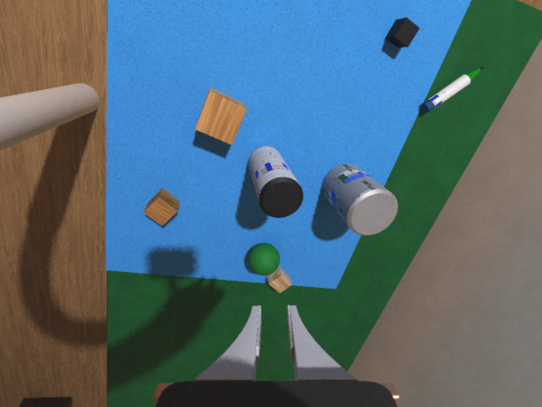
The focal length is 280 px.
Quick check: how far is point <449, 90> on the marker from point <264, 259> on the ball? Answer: Point <449, 90> on the marker and point <264, 259> on the ball are 39 centimeters apart.
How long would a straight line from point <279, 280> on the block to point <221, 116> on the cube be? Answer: Measured in 3D, the distance from point <279, 280> on the block to point <221, 116> on the cube is 32 centimeters.
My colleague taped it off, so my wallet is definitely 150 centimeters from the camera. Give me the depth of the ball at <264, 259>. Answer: The depth of the ball at <264, 259> is 46 centimeters.
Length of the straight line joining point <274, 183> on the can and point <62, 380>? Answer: The segment joining point <274, 183> on the can and point <62, 380> has a length of 192 centimeters.
